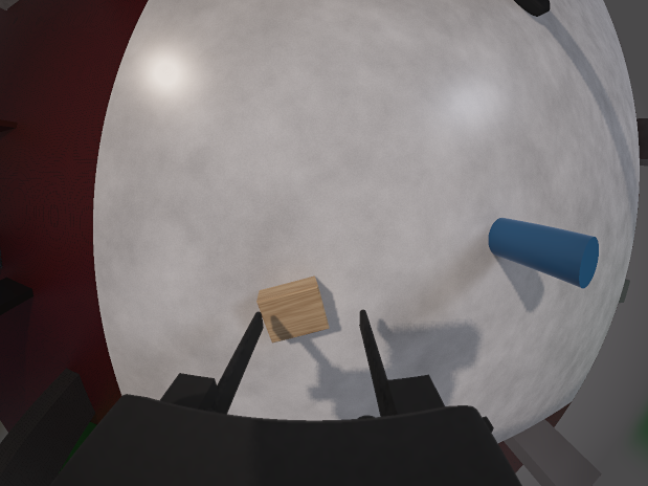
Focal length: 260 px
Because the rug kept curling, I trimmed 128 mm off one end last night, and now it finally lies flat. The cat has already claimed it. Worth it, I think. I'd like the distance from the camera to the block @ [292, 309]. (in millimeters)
145 mm

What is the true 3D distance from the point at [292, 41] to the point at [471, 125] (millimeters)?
141 mm

